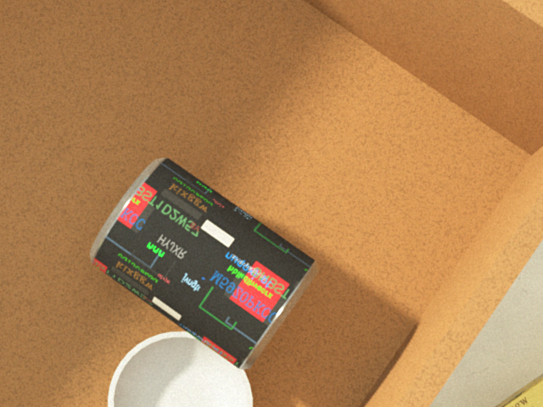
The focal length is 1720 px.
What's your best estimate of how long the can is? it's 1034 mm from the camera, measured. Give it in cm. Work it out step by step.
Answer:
Distance ~ 103.4 cm (from the question)
Edges: (119, 203), (283, 319)
Span in pixels = sqrt((283 - 119)**2 + (319 - 203)**2) = 201 px
True span = distance * span in pixels / focal length = 103.4 * 201 / 1720 = 12.1 cm
